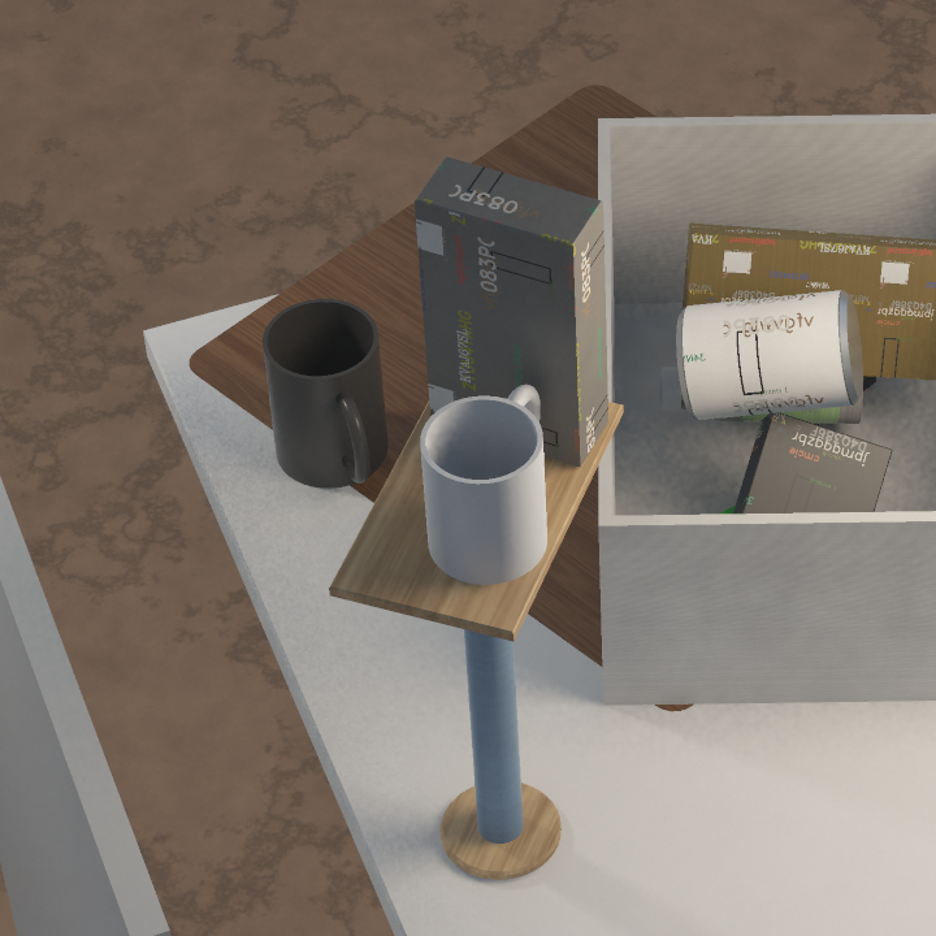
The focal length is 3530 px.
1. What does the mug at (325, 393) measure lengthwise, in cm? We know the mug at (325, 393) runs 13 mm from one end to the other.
It looks closer to 13 cm, so I'd double-check that 13 mm.
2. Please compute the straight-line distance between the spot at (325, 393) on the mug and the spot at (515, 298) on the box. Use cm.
45 cm
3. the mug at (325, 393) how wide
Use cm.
8 cm
